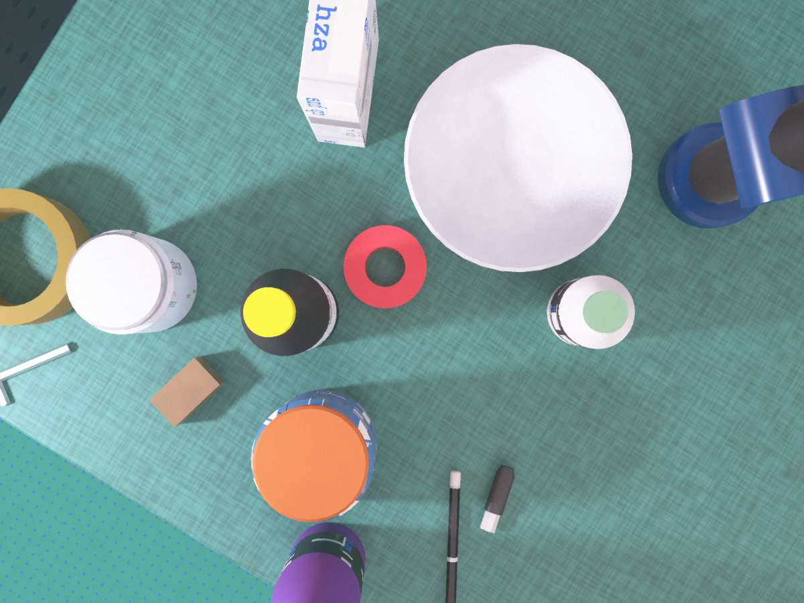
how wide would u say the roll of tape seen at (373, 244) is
The roll of tape seen at (373, 244) measures 6.5 cm across.
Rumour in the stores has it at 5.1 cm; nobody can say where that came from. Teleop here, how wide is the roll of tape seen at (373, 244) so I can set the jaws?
The true width of the roll of tape seen at (373, 244) is 6.5 cm.
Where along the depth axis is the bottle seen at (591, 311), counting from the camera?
Along the camera's viewing axis, the bottle seen at (591, 311) is 79.1 cm out.
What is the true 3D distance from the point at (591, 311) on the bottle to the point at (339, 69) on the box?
Measured point to point, the point at (591, 311) on the bottle and the point at (339, 69) on the box are 24.3 cm apart.
